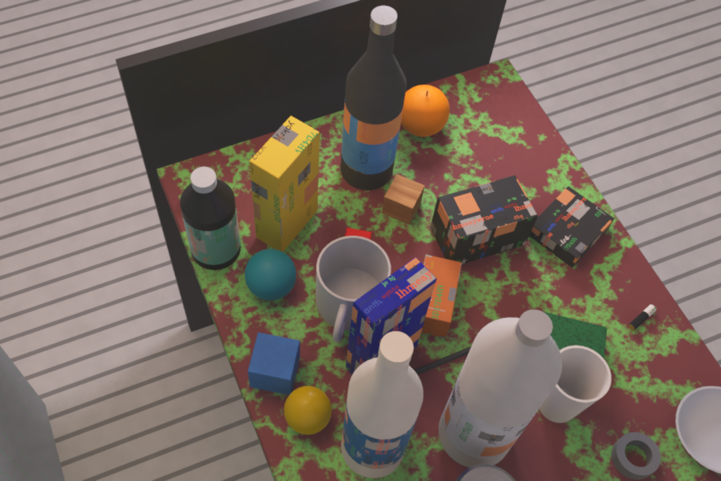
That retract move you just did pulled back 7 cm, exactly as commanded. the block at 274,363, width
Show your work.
Depth ≈ 101.6 cm
Opposite edges: (251, 358), (296, 368)
Span in the image = √((296 − 251)² + (368 − 358)²) = 46 px
Focal length ≈ 850 px
True span = depth × span in the image ÷ focal length = 101.6 × 46 ÷ 850 = 5.5 cm
